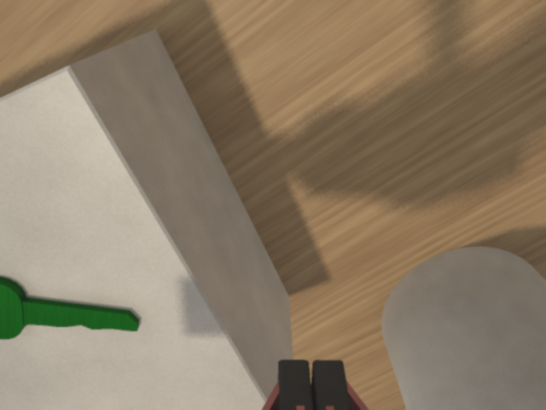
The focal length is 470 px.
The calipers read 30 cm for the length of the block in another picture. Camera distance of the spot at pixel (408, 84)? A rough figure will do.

About 21 cm from the camera.

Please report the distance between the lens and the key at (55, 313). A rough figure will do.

14 cm, roughly.

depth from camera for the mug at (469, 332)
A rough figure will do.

It's 20 cm away.

